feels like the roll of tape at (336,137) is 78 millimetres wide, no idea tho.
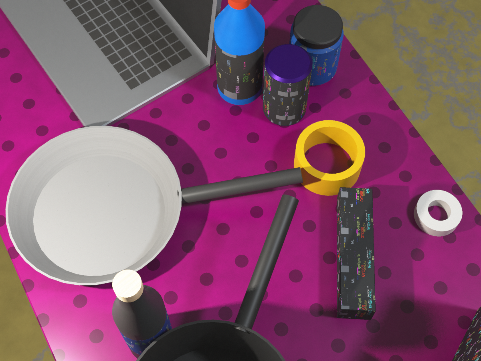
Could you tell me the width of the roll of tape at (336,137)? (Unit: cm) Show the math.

Distance from the camera ≈ 103.3 cm
Edge pixels: (295, 149), (361, 166)
Span in the image = √((361 - 295)² + (166 - 149)²) = 68 px
Focal length ≈ 740 px
Actual span = distance from the camera × span in the image / focal length = 103.3 × 68 / 740 = 9.5 cm
